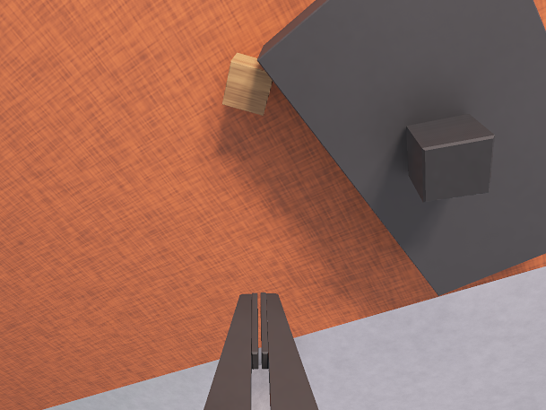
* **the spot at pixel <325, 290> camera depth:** 39 cm
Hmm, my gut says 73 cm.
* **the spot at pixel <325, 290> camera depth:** 39 cm
